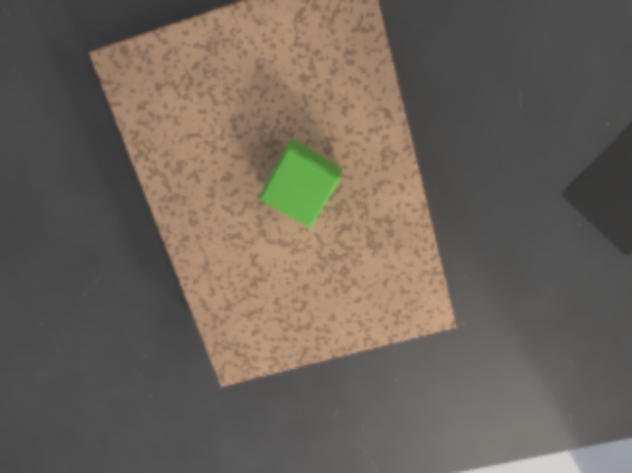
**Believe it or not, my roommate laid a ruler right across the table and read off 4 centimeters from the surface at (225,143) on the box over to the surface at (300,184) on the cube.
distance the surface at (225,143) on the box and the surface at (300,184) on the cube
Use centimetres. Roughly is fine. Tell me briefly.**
4 centimeters

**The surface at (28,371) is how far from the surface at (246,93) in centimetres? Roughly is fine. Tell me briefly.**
Straight line: 19 centimeters.

